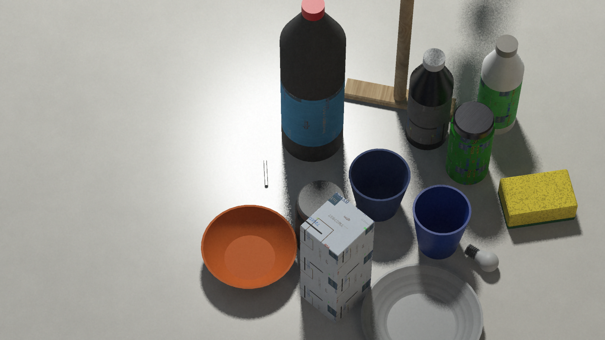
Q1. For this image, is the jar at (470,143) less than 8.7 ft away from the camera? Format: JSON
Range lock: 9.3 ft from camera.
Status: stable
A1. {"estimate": false}

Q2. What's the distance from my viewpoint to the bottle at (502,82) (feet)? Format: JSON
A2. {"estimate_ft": 9.4}

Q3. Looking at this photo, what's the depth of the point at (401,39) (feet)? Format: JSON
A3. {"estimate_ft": 9.4}

